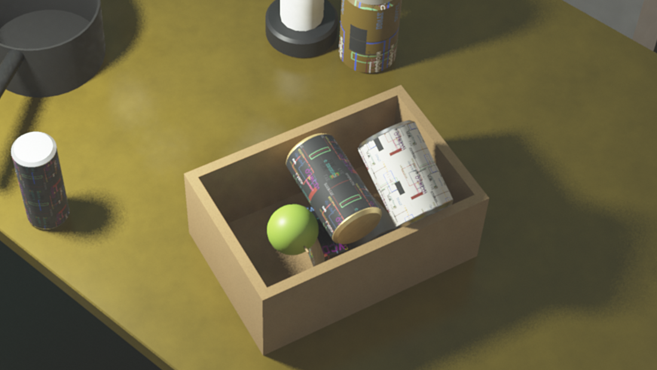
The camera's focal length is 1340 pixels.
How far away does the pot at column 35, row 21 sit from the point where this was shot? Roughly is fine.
6 ft
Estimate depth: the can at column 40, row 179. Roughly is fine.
5 ft
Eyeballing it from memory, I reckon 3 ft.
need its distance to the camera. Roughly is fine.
5 ft
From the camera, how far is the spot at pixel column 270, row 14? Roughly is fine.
6 ft
